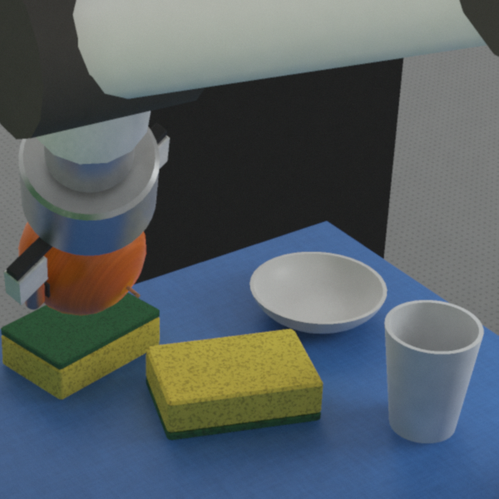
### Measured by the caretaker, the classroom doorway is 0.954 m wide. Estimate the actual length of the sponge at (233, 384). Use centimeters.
12

